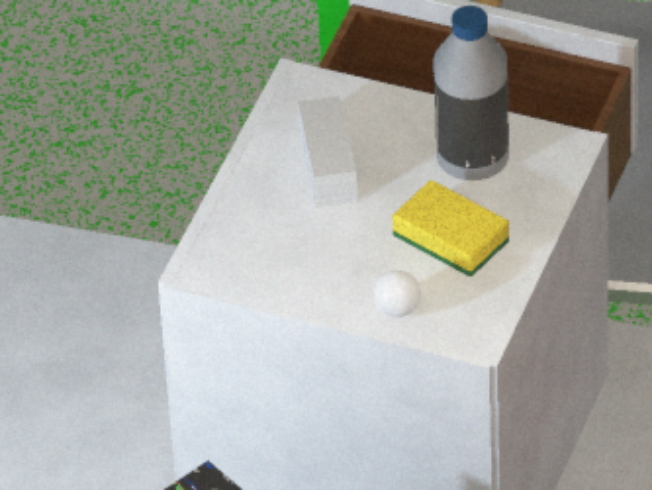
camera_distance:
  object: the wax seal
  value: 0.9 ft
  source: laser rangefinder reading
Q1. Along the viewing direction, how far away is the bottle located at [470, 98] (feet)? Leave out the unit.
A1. 14.4

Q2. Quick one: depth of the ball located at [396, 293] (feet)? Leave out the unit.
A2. 14.1

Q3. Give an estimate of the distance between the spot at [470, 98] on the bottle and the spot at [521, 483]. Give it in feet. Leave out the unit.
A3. 1.1

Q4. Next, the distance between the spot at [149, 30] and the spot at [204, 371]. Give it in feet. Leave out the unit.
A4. 5.7

